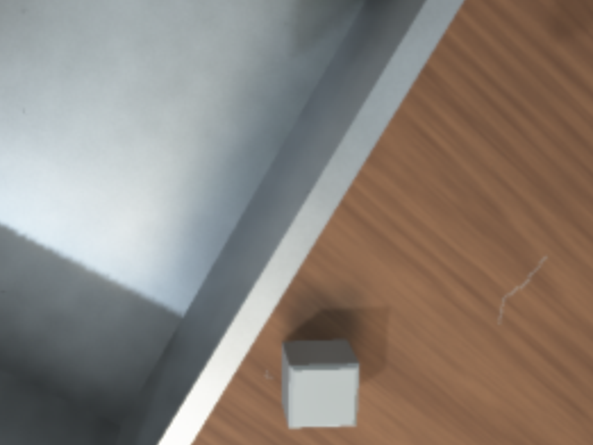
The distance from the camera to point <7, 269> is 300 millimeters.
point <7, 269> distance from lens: 300 millimeters
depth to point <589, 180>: 333 millimeters
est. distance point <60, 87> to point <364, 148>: 134 millimeters
